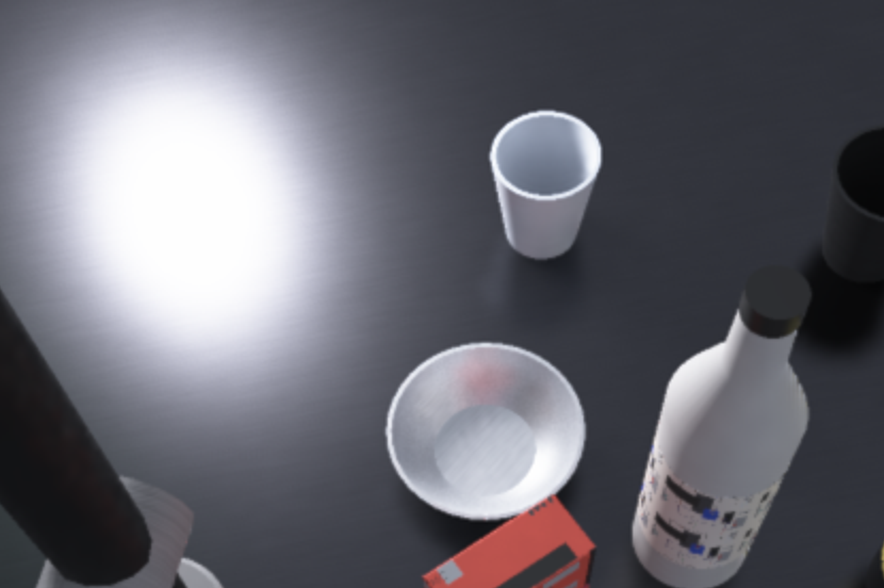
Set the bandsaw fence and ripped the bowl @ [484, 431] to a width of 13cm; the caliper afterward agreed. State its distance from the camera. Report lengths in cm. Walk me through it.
Physical size ≈ 13.0 cm (your figure)
Edges: (388, 431), (582, 431)
Apparent size = 582 - 388 = 194 px
Focal length ≈ 1320 px
Distance from the camera = focal length * physical size / apparent size = 1320 * 13.0 / 194 = 88.5 cm
